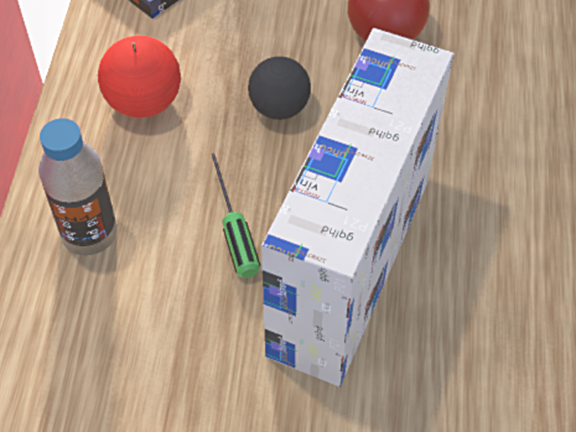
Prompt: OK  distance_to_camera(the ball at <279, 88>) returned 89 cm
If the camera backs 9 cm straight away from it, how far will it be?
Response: 98 cm.

